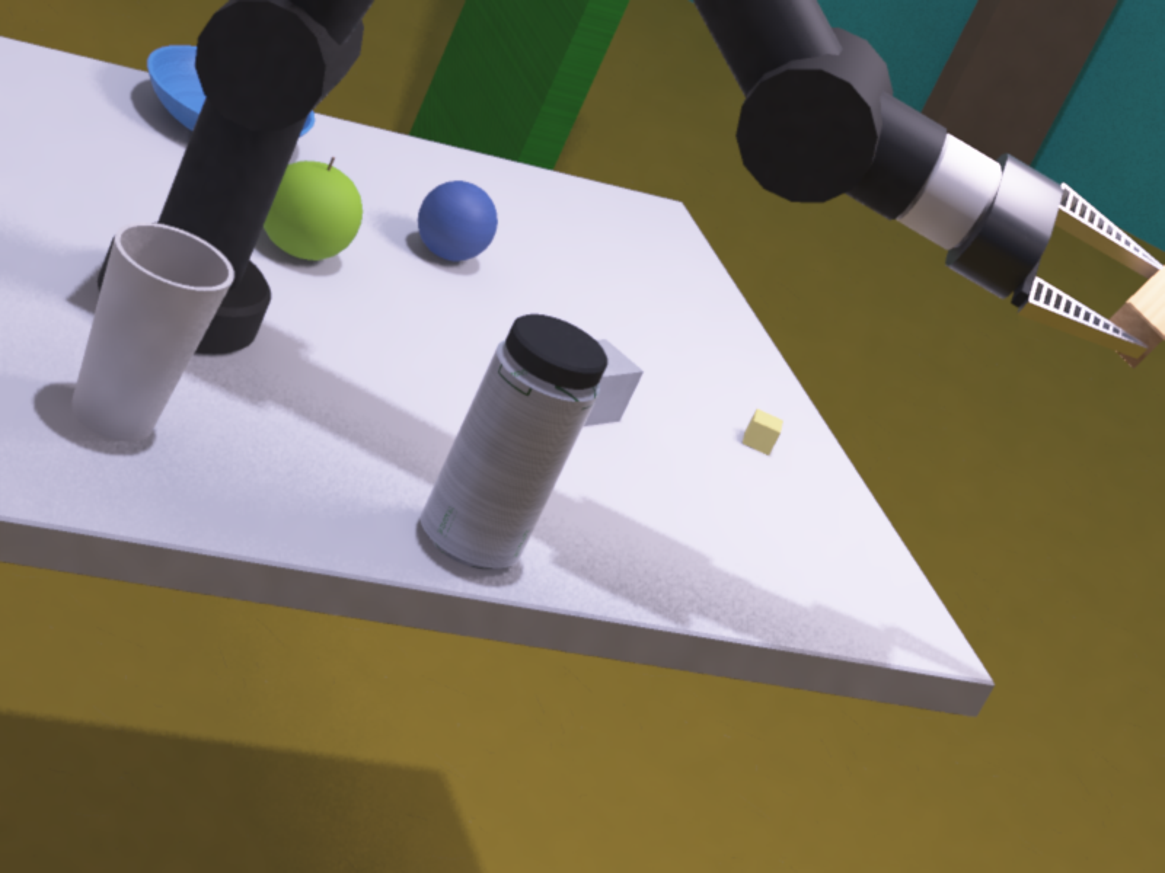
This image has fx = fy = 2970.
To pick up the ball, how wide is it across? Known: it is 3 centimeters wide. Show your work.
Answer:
Physical size = 3.0 cm (given)
There's nothing to calculate: the width is 3.0 cm.
